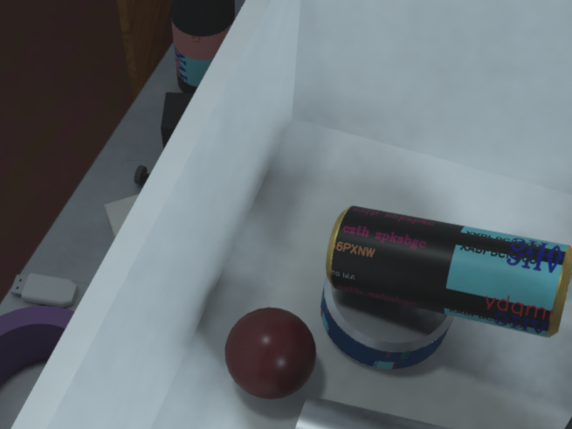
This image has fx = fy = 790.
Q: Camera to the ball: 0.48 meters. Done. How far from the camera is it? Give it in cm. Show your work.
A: Depth = 48.0 cm (from the question)
No estimate is needed, so the answer is 48.0 cm.
